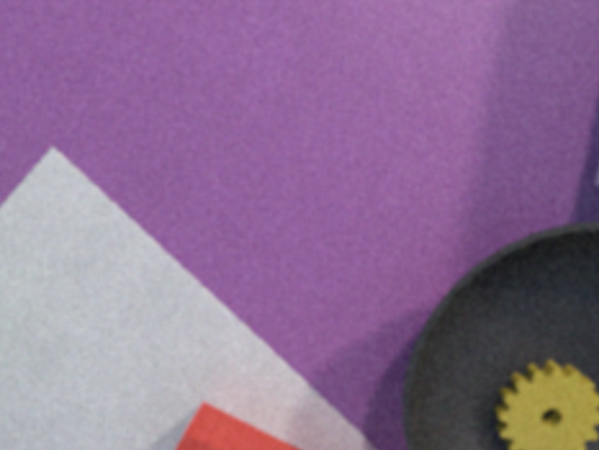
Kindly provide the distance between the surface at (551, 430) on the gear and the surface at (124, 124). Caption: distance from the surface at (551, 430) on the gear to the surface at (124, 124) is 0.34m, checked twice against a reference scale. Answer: Straight line: 0.34m.
